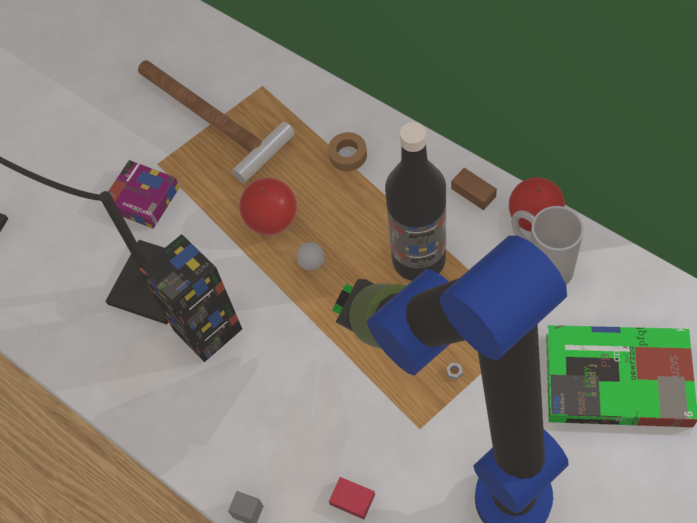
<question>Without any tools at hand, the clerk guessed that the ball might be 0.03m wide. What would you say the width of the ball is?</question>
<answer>About 0.04m.</answer>
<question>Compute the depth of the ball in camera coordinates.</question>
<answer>About 1.39m.</answer>
